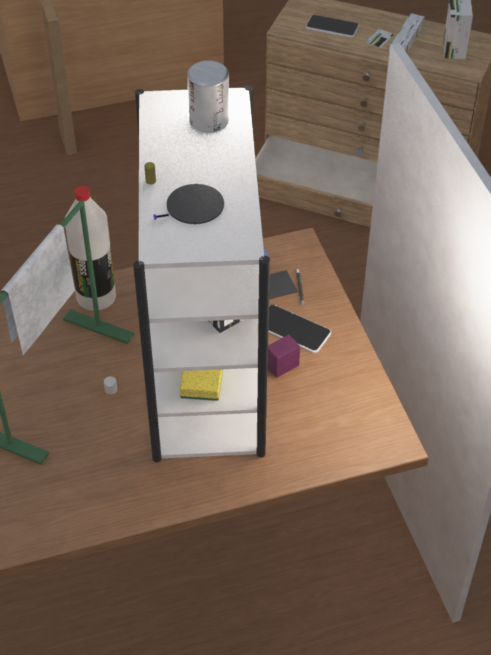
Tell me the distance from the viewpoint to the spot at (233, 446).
2.35 m
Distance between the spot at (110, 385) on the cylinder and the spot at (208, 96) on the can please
0.66 m
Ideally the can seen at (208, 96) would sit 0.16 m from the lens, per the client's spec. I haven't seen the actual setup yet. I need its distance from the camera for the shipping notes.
2.1 m
